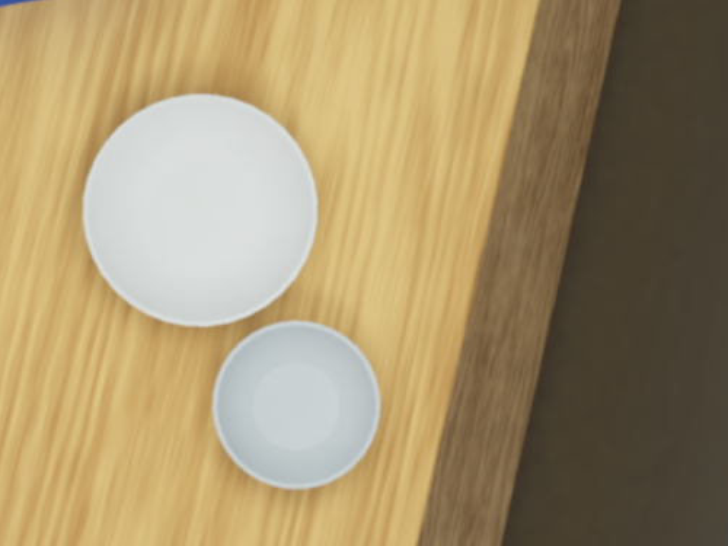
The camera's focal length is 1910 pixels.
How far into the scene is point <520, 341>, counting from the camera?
2.33 m
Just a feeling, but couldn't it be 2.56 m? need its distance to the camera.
2.33 m
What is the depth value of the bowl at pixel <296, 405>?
1.41 m
